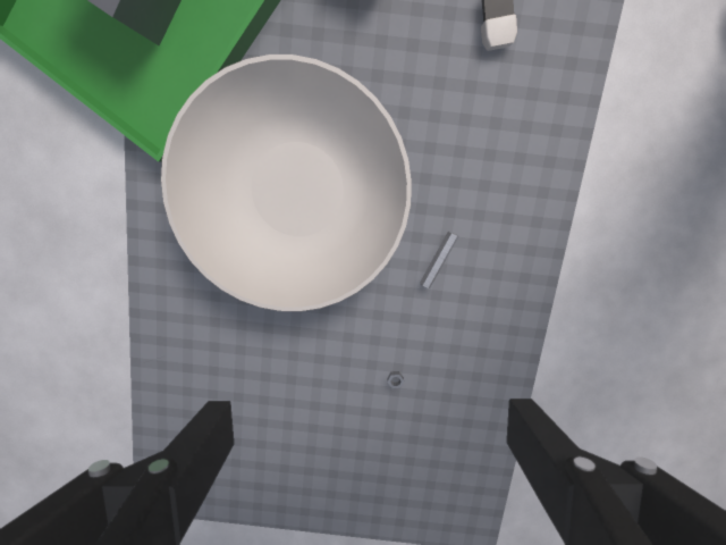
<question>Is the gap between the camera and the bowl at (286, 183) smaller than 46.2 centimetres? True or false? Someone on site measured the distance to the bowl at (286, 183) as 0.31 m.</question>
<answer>True</answer>
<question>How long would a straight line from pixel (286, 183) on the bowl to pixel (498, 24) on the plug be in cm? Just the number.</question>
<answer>18.8</answer>
